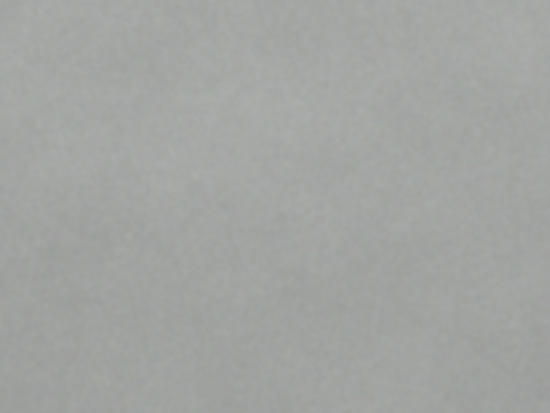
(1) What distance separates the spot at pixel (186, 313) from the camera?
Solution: Approximately 27.6 cm
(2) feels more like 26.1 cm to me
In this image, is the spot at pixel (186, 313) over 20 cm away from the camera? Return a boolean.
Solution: True
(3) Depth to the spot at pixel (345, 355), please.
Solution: Approximately 26.3 cm
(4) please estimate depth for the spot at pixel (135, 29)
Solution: Approximately 31.4 cm
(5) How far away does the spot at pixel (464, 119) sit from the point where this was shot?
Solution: Approximately 28.1 cm
